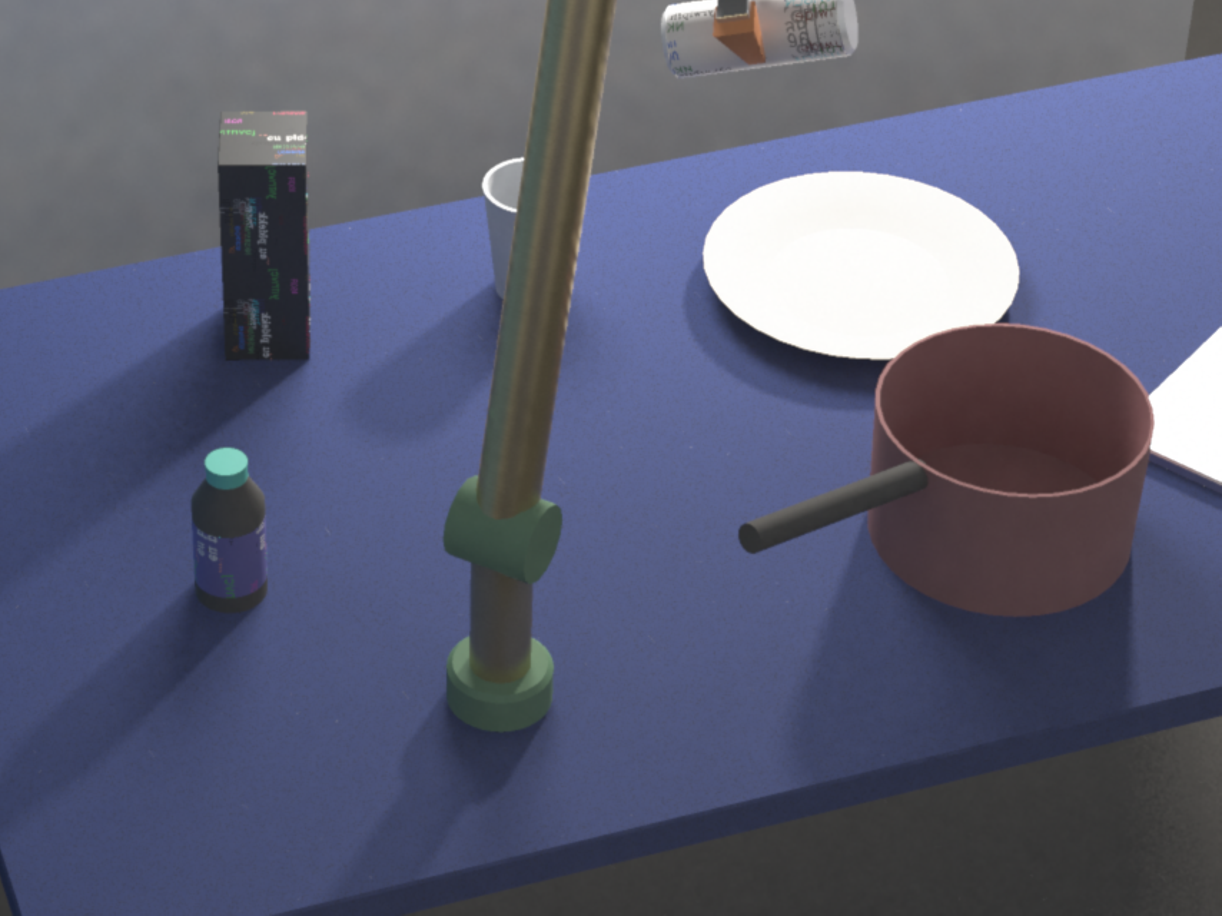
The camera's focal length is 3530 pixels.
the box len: 0.2 metres
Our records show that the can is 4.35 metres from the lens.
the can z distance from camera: 4.35 metres
